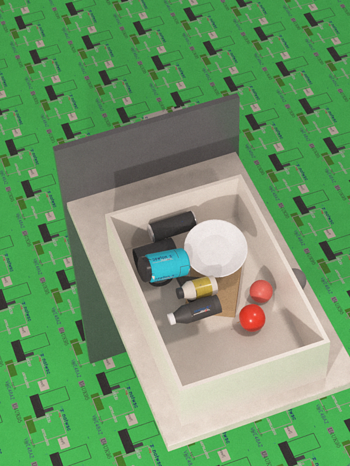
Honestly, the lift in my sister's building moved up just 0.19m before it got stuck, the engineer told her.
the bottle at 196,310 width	0.05m.
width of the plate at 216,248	0.16m.
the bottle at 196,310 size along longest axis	0.14m.
